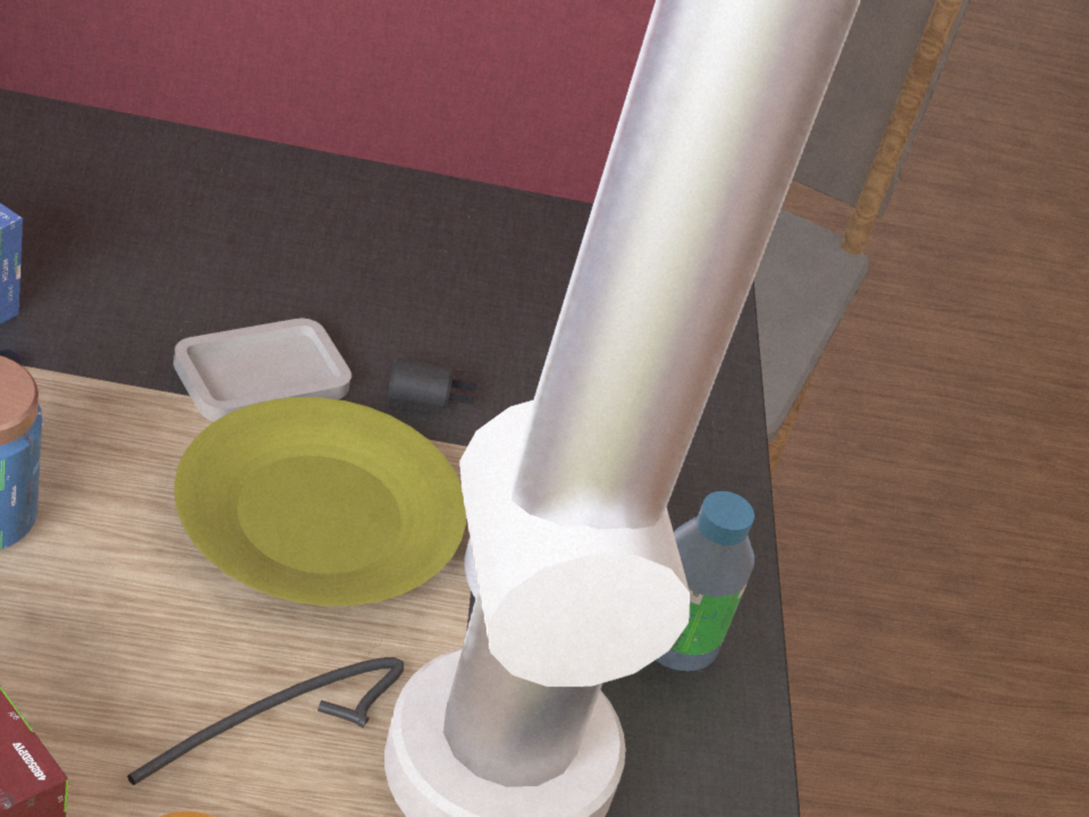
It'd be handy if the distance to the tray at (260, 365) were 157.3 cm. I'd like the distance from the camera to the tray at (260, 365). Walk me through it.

Actual span ≈ 10.1 cm
Opposite edges: (182, 382), (339, 354)
Apparent span = √((339 − 182)² + (382 − 354)²) = 159 px
Focal length ≈ 1940 px
Depth = focal length × actual span ÷ apparent span = 1940 × 10.1 ÷ 159 = 123.2 cm
